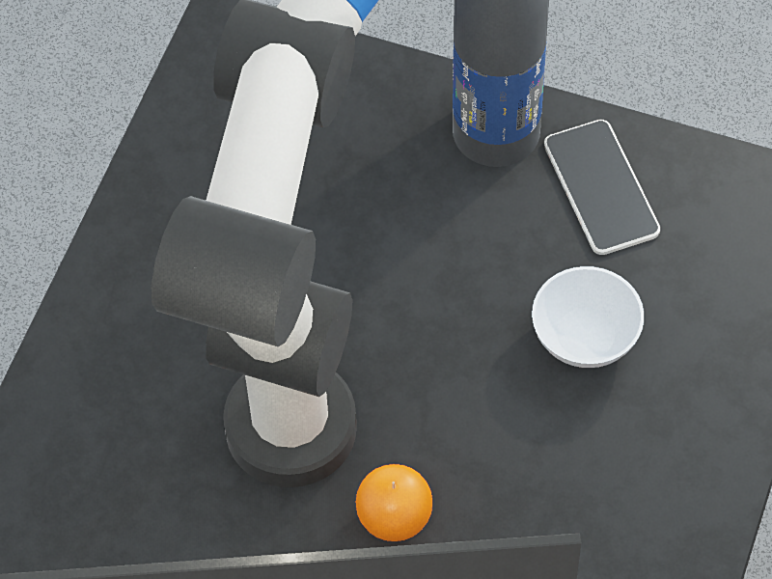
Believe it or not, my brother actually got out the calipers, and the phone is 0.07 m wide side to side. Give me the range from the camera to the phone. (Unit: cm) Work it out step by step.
Physical span = 7.0 cm (your figure)
Opposite edges: (570, 201), (632, 172)
Span in pixels = √((632 - 570)² + (201 - 172)²) = 68 px
Focal length ≈ 2400 px
Distance = focal length × physical span / span in pixels = 2400 × 7.0 / 68 = 247.1 cm
